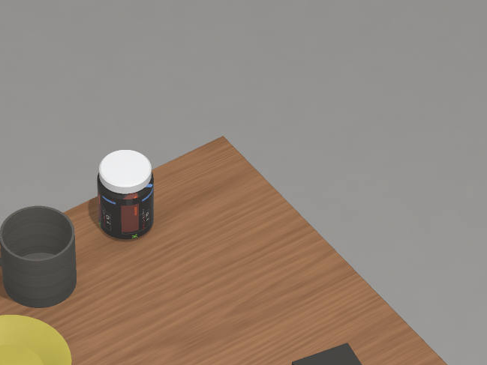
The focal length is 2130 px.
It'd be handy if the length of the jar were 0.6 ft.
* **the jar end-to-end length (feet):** 0.3
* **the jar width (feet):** 0.2
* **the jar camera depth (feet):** 8.2
